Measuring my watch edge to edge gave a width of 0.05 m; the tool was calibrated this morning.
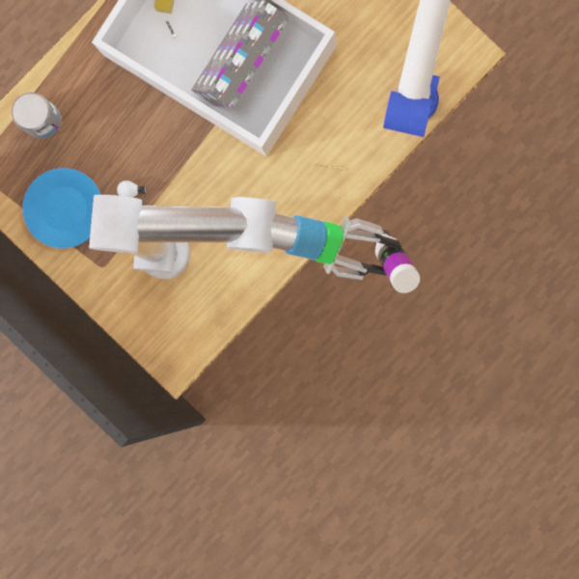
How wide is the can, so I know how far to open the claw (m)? 0.07 m.
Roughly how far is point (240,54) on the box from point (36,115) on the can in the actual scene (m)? 0.41 m.
